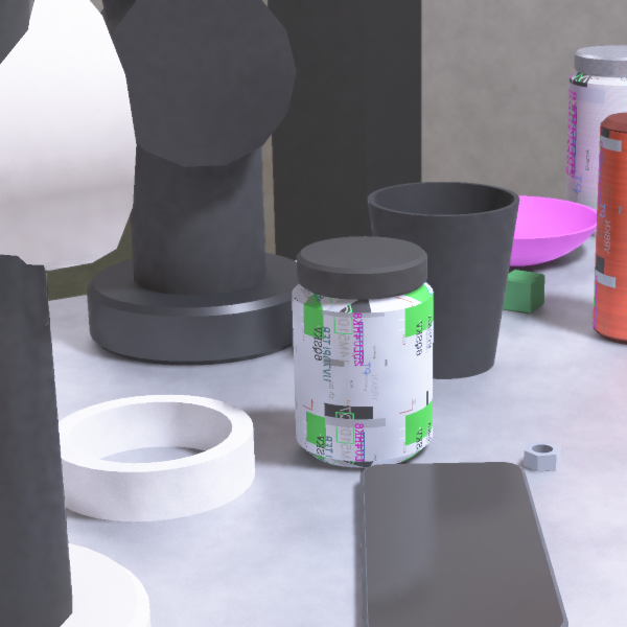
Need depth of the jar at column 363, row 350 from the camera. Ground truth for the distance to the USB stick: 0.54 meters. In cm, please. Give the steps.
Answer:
Real size ~ 11.4 cm
Opposite edges: (362, 236), (362, 467)
Size in the image = 467 - 236 = 231 px
Focal length ~ 1450 px
Depth = focal length * real size / size in the image = 1450 * 11.4 / 231 = 71.6 cm
